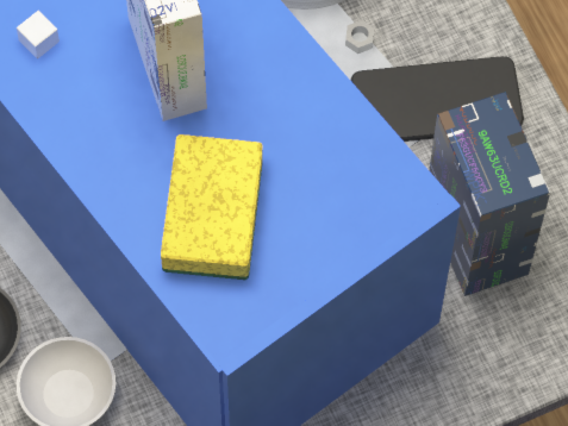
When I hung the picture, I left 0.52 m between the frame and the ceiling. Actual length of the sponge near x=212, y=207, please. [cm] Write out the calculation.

Distance ≈ 192.7 cm
Edges: (203, 275), (220, 138)
Apparent size = √((220 - 203)² + (275 - 138)²) = 138 px
Focal length ≈ 2450 px
Actual size = distance · apparent size / focal length = 192.7 · 138 / 2450 = 10.9 cm
